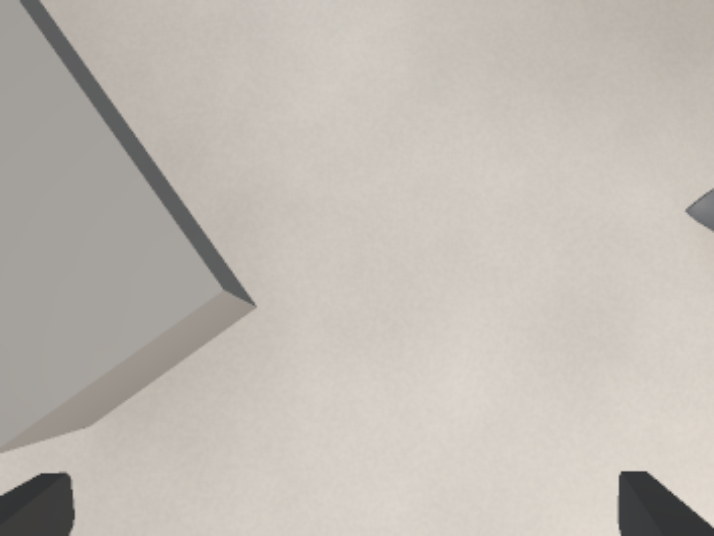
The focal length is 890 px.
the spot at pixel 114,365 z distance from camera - 107 mm
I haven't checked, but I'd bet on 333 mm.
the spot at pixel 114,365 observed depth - 107 mm
